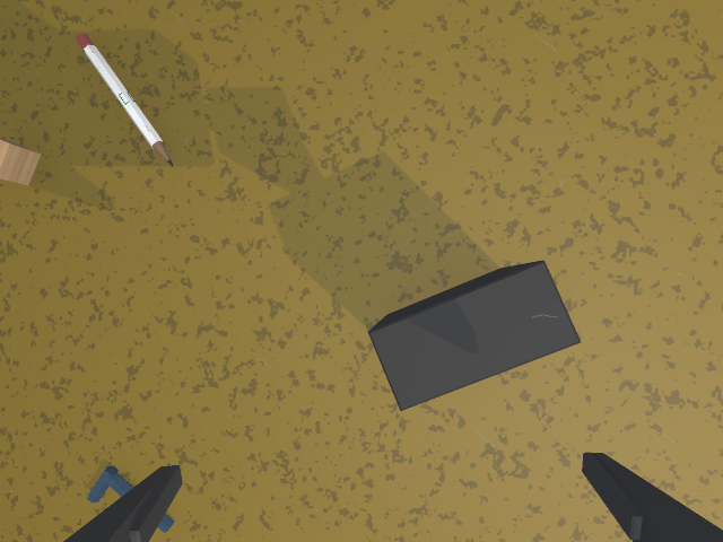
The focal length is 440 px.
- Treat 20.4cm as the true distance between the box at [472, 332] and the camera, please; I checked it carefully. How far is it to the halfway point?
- 10.2cm
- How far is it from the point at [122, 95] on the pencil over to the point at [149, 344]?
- 19.9cm
